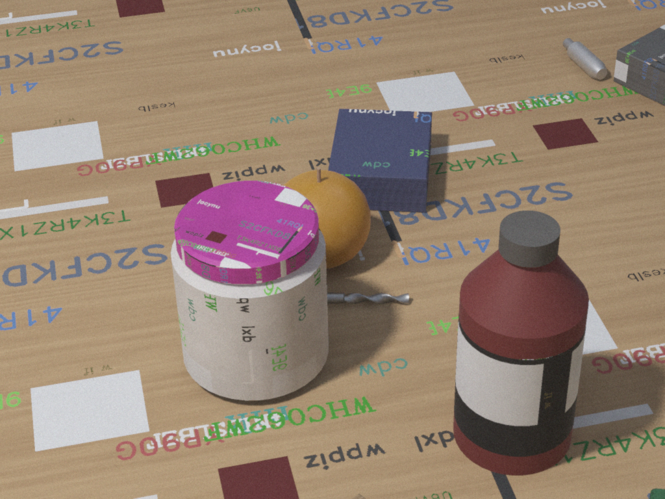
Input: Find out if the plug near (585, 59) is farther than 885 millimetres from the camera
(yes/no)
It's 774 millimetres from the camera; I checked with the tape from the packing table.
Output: no
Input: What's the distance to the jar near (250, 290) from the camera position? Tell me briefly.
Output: 532 millimetres.
